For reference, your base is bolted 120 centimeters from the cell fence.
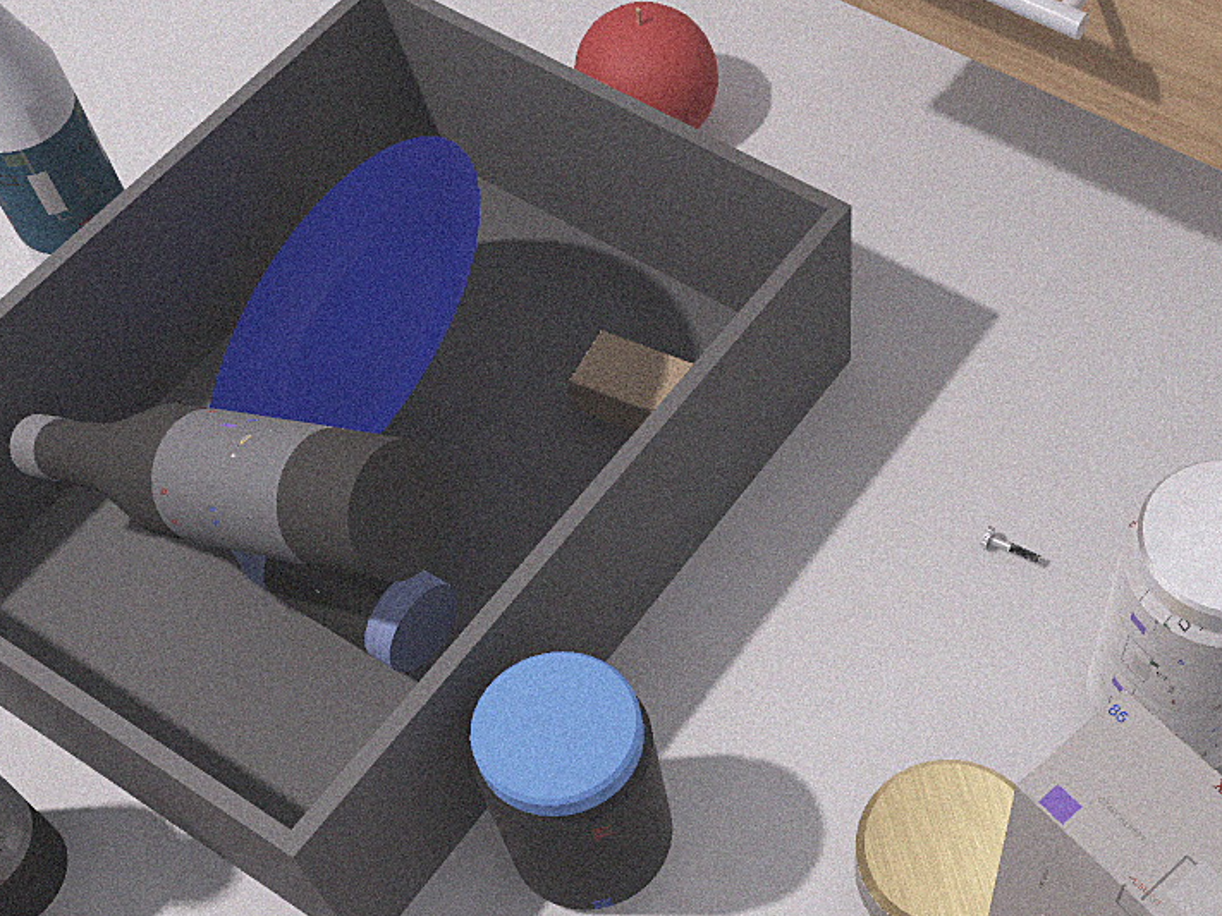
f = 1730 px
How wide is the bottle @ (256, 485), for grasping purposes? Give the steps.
Depth: about 73.7 cm
Endpoints: (217, 545), (243, 414)
Size in the image = sqrt((243 - 217)^2 + (545 - 414)^2) = 134 px
True size = depth * size in the image / focal length = 73.7 * 134 / 1730 = 5.7 cm
